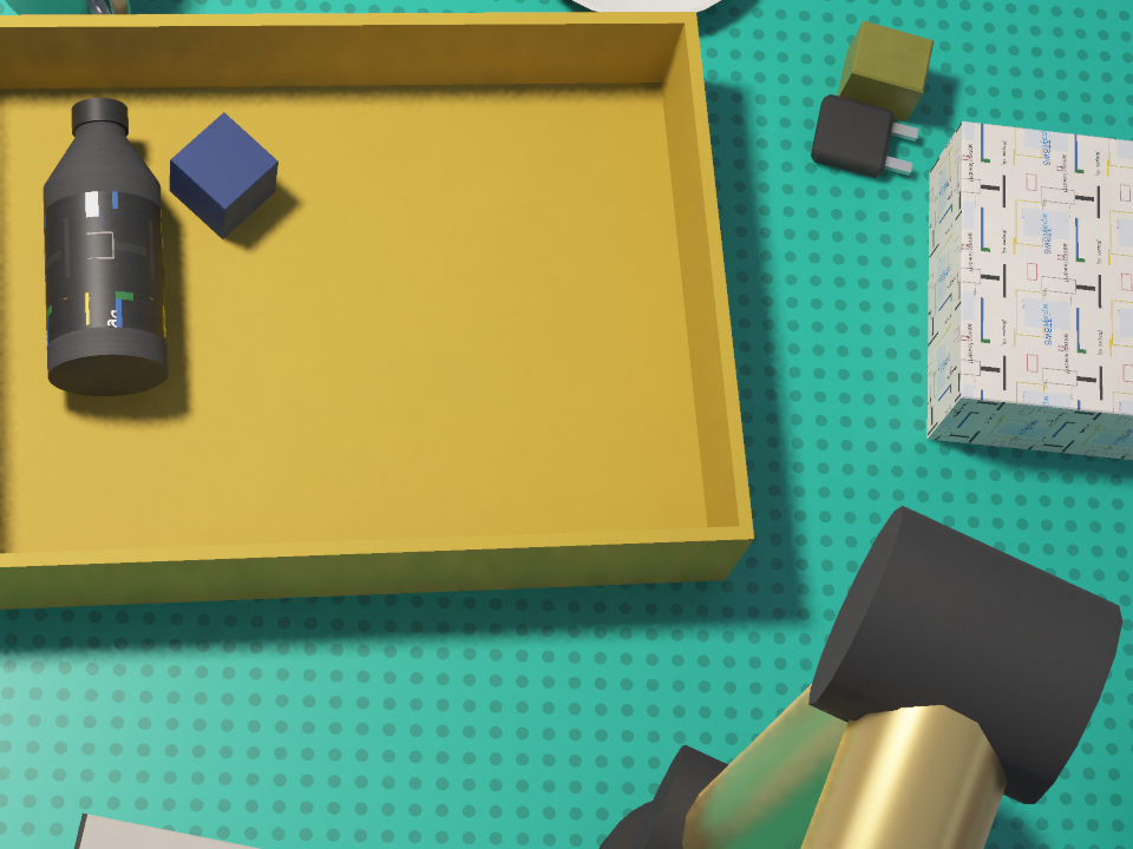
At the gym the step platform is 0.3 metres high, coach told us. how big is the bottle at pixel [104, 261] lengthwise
Looks like 0.16 metres.

